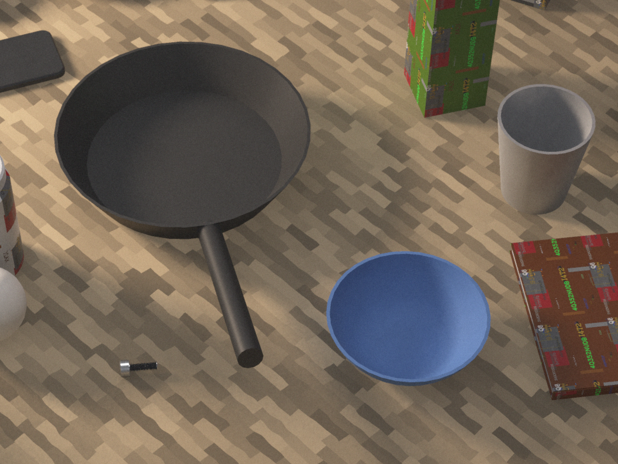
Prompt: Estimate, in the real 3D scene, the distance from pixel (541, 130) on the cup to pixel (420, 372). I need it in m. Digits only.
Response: 0.28

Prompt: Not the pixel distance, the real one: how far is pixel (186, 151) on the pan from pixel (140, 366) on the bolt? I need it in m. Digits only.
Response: 0.26

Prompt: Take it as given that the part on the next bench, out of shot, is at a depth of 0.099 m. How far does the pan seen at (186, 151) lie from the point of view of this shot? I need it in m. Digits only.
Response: 1.58

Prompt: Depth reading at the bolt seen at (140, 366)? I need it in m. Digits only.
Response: 1.41

